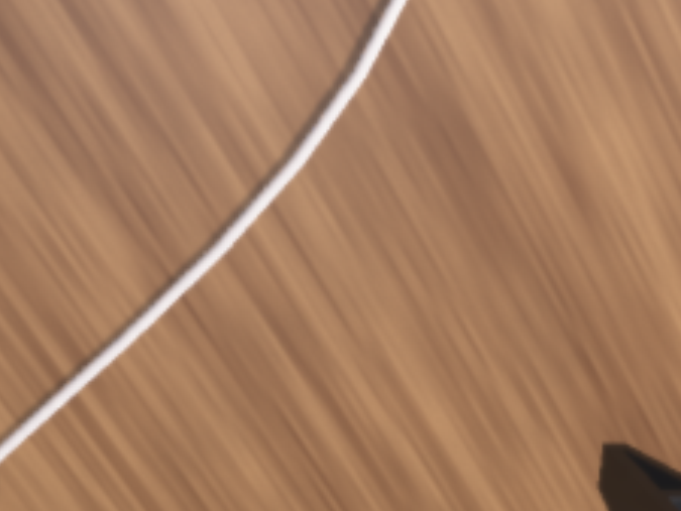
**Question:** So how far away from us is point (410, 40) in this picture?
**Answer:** 25 centimetres

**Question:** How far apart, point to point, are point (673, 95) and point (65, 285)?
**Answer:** 14.6 centimetres

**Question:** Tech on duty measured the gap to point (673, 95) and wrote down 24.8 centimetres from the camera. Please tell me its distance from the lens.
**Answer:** 24.8 centimetres

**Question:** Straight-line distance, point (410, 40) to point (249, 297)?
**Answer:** 6.6 centimetres

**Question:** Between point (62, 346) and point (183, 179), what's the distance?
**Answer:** 4.7 centimetres

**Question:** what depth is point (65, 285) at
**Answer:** 24.4 centimetres

